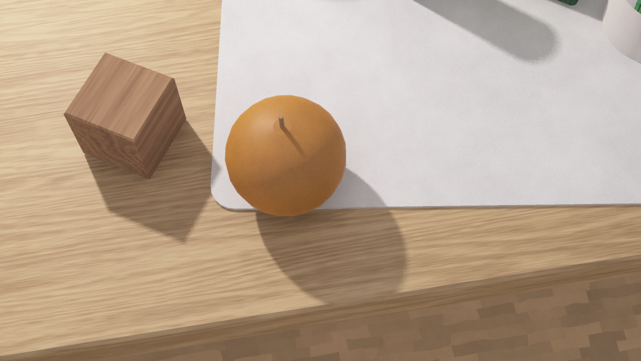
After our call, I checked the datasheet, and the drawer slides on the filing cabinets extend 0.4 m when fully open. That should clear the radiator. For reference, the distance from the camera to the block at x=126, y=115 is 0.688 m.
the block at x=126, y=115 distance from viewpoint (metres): 0.688
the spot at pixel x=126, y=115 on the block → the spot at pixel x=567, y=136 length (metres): 0.337
